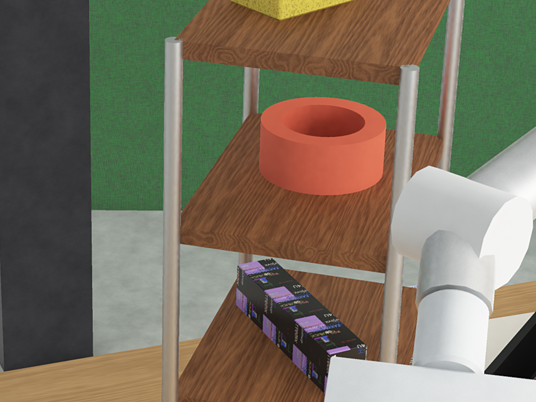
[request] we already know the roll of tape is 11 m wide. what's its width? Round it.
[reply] I think there's been a mix-up: it looks like 11 centimeters, not 11 m.
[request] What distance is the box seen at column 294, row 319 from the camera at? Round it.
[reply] 159 centimeters
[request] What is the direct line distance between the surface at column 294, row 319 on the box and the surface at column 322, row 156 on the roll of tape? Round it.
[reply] 16 centimeters
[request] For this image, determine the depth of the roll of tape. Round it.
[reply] 152 centimeters
